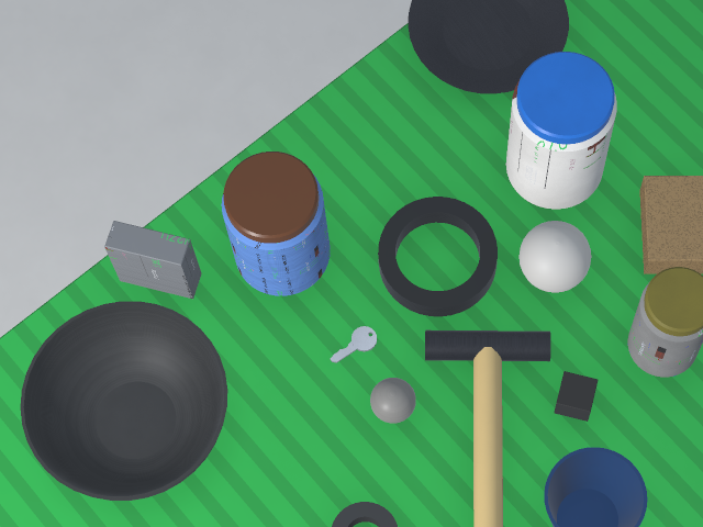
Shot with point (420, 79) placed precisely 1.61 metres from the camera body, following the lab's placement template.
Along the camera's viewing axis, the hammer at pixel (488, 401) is 1.47 metres out.
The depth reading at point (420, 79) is 1.61 metres.
